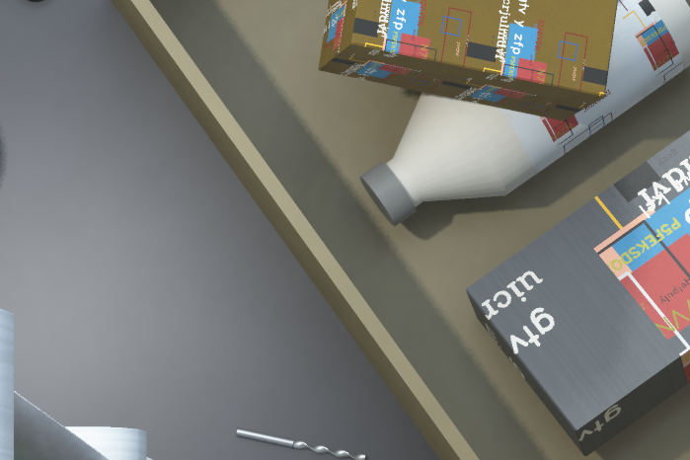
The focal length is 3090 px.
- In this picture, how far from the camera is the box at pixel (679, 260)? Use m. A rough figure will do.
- roughly 1.5 m
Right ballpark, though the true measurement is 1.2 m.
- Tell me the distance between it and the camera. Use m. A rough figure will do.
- 1.2 m
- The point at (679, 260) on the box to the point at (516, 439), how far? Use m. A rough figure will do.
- roughly 0.1 m
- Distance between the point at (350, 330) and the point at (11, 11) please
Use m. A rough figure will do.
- roughly 0.2 m
